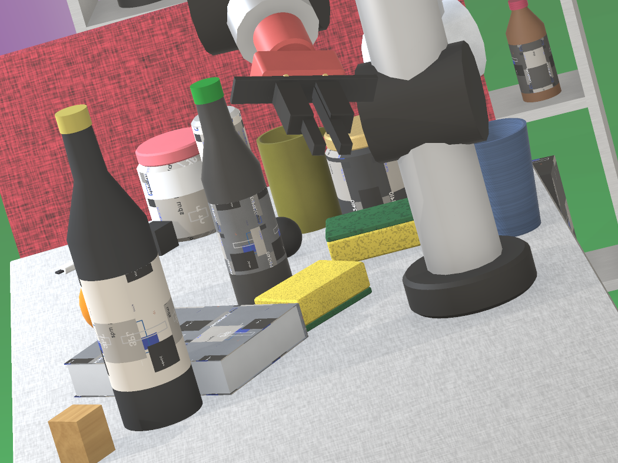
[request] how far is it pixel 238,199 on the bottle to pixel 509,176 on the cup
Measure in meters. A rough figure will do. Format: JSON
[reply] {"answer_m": 0.3}
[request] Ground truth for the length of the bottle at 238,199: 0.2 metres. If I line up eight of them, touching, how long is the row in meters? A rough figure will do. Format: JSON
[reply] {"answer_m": 1.6}
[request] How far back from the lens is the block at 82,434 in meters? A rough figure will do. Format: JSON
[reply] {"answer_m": 2.8}
